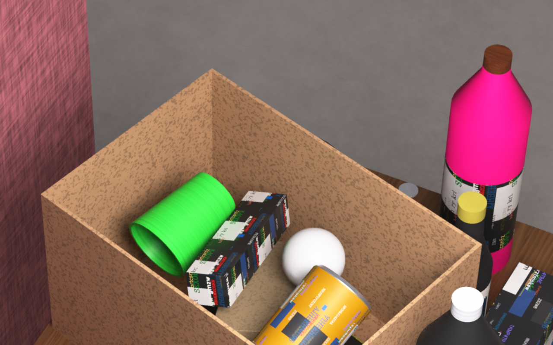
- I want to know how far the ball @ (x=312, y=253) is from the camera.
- 2.23 m
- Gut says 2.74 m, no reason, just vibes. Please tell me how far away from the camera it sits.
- 2.23 m
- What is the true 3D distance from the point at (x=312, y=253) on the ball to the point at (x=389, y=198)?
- 0.11 m
